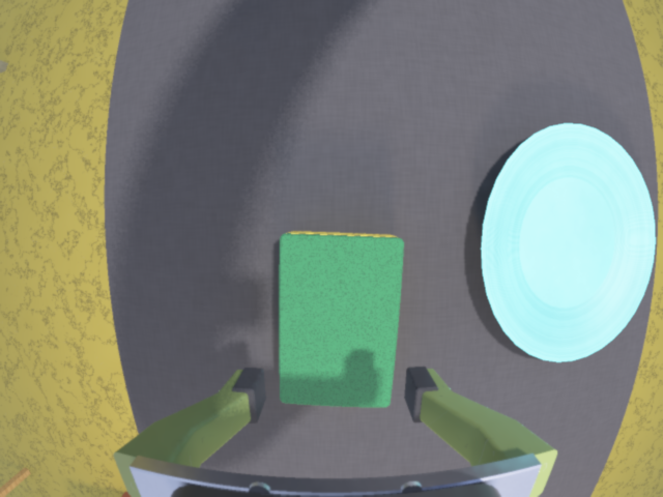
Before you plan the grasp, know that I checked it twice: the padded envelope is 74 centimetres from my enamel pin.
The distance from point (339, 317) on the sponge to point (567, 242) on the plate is 19 centimetres.
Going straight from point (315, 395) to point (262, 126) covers 19 centimetres.
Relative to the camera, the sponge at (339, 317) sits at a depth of 21 centimetres.
